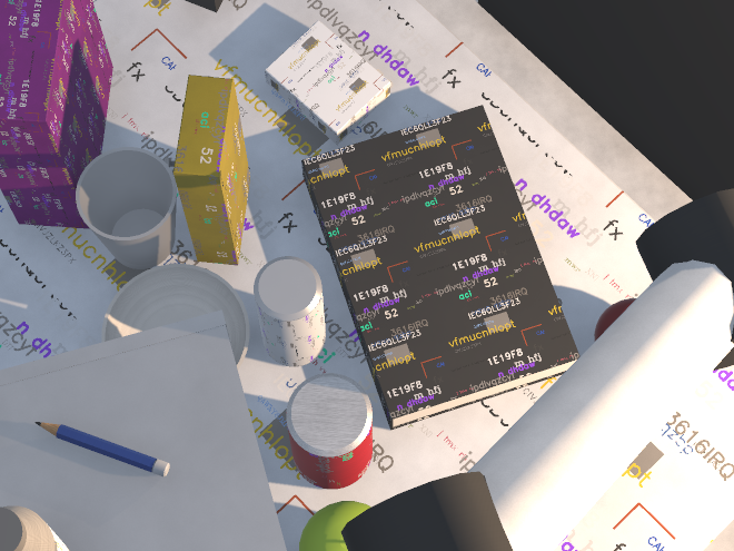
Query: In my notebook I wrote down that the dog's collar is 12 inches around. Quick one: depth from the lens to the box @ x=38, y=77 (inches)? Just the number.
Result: 52.5
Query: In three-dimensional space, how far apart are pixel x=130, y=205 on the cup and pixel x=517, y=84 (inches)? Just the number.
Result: 38.7
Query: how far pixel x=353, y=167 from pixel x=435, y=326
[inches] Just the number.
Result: 6.2
